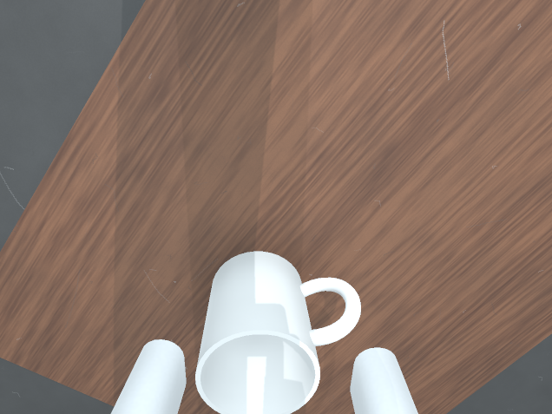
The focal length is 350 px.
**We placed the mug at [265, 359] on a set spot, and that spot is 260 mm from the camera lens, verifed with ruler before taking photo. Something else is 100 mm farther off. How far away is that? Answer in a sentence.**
That comes to 360 mm.

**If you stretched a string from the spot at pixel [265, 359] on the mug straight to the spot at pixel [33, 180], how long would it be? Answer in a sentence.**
It comes to 208 mm.

